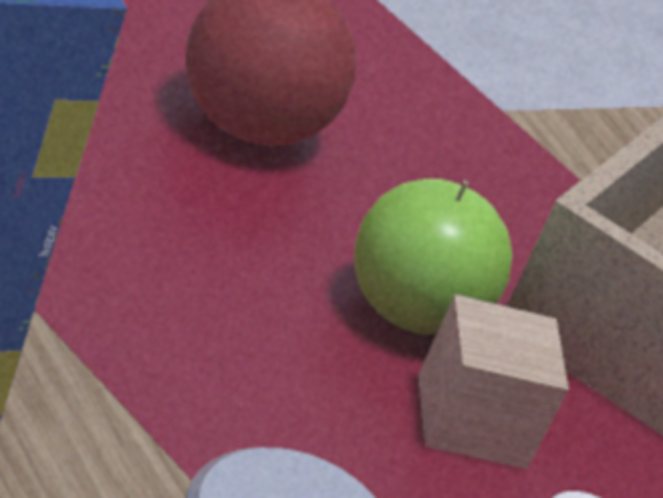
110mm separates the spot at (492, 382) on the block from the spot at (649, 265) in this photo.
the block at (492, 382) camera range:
1010mm
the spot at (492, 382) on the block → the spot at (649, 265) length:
110mm
